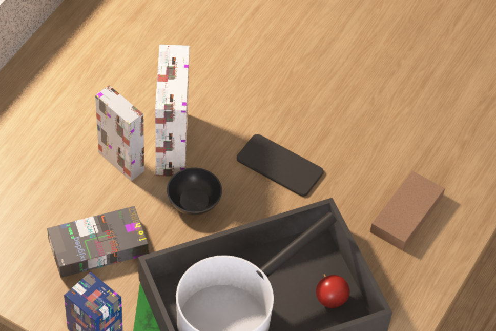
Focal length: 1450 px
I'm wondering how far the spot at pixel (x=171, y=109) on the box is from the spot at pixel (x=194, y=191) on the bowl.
about 0.7 feet

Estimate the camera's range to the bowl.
about 9.1 feet

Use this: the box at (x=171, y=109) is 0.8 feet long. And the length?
0.8 feet

